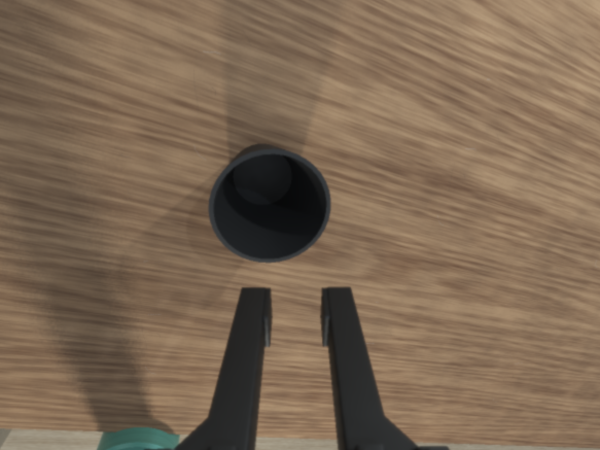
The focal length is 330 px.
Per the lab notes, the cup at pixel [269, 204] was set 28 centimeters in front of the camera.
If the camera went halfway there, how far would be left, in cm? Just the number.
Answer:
14
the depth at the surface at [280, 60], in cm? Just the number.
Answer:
23.8
